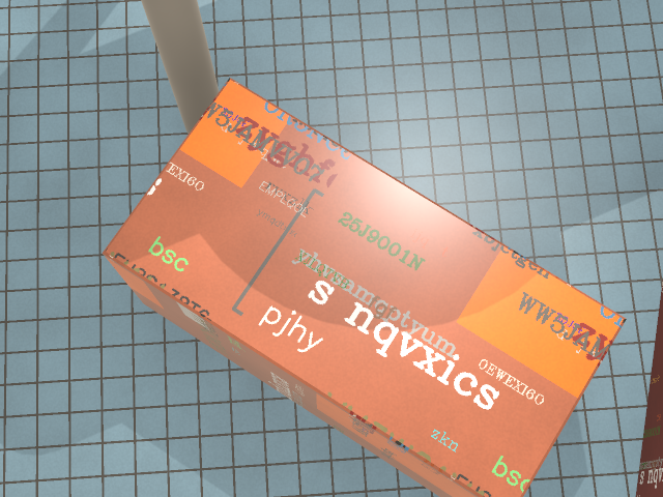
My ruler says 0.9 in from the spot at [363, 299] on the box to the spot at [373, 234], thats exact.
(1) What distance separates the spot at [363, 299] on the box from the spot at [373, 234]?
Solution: The Euclidean distance from the spot at [363, 299] on the box to the spot at [373, 234] measures 0.9 in.
